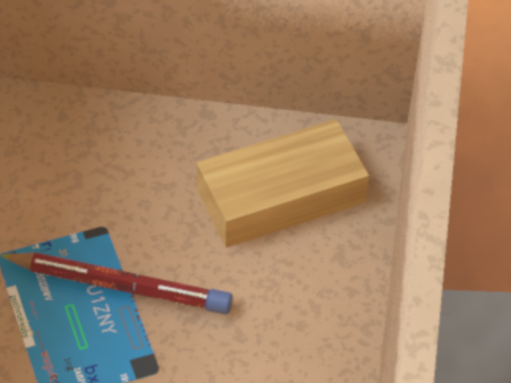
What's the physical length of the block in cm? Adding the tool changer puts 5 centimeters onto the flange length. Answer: 7.6 centimeters
